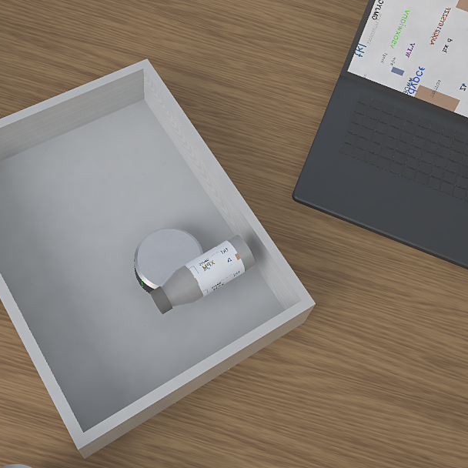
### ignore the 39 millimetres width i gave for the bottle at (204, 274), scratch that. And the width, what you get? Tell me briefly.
It's about 42 millimetres across.

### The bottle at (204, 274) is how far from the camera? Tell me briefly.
It's roughly 800 millimetres from the lens.

